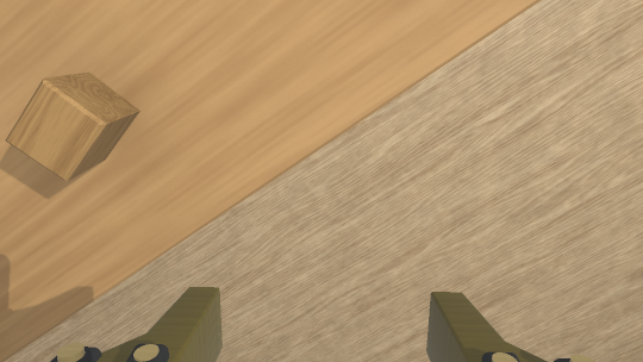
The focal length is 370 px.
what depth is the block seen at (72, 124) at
6 inches
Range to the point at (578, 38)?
40.2 inches
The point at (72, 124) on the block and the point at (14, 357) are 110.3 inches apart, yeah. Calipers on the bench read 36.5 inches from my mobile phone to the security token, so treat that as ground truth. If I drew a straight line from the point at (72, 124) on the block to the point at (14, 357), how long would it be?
110.3 inches
